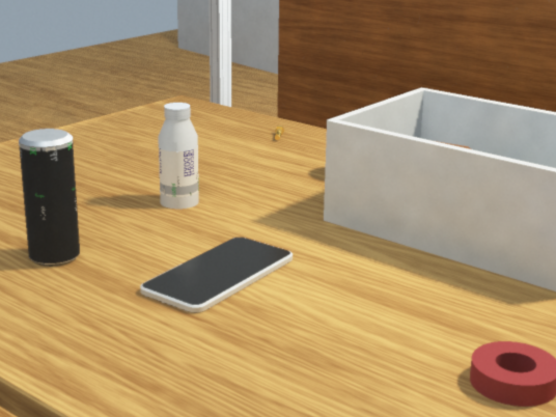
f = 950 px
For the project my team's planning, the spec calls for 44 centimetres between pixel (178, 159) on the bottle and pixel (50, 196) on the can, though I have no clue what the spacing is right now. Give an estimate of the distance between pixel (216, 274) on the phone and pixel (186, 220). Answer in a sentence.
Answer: I get 17 centimetres.
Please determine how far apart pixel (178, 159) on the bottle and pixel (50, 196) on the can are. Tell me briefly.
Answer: About 21 centimetres, straight-line.
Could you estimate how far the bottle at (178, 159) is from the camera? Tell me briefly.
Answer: Estimated at 111 centimetres.
